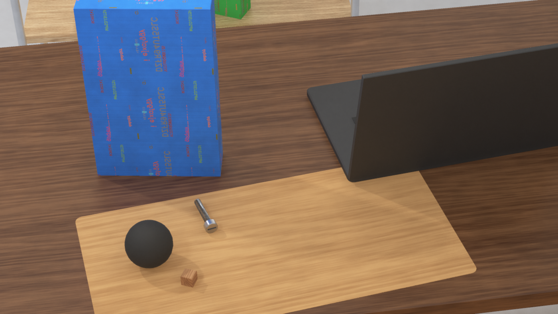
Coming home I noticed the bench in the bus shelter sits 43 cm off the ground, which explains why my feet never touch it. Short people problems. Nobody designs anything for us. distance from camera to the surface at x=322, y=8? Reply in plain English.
About 281 cm from the camera.
